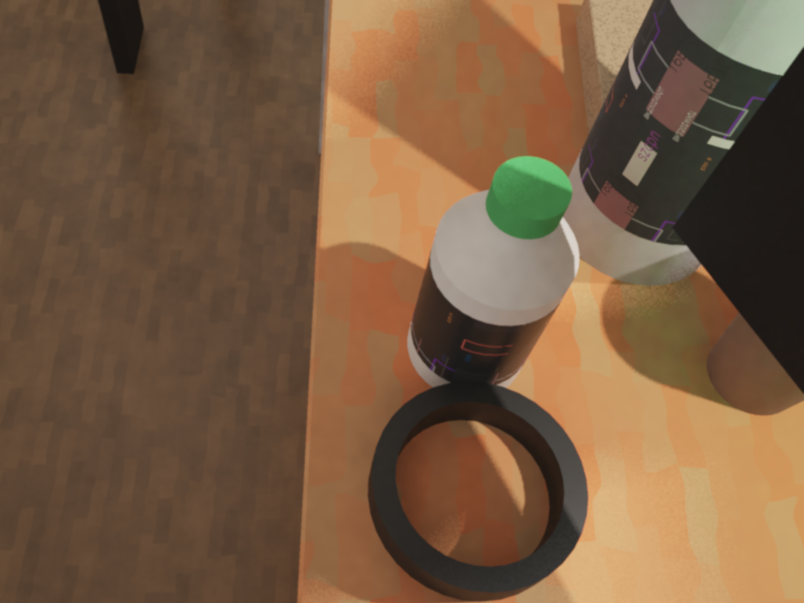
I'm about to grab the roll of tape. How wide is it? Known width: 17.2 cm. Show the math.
Actual size = 17.2 cm (given)
Answer: 17.2 cm
